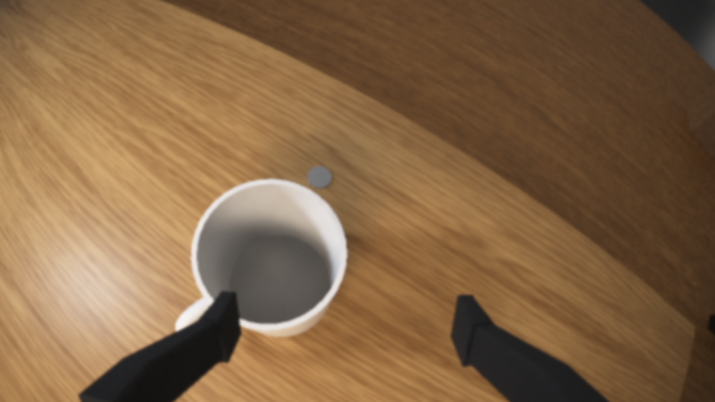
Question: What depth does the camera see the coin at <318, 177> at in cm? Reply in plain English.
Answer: Estimated at 34 centimetres.

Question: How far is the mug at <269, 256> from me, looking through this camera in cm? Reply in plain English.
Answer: I'd say 30.1 centimetres.

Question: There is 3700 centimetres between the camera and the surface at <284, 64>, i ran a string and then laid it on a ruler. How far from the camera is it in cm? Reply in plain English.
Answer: 3700 centimetres can't be right. It looks like about 39.6 centimetres.

